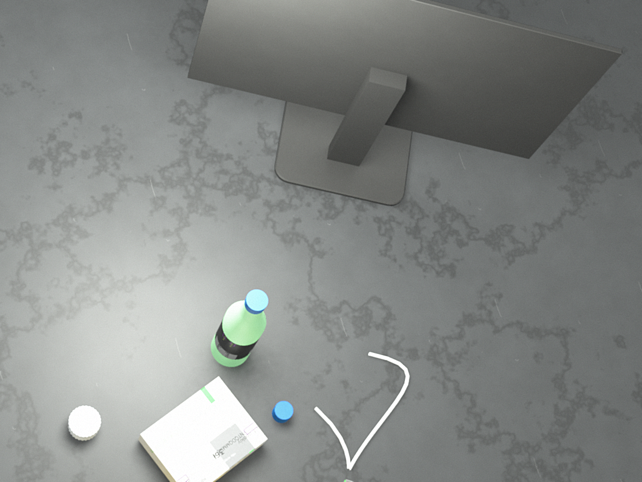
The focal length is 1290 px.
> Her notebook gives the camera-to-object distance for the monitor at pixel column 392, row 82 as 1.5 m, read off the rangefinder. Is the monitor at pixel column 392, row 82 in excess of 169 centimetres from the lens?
no
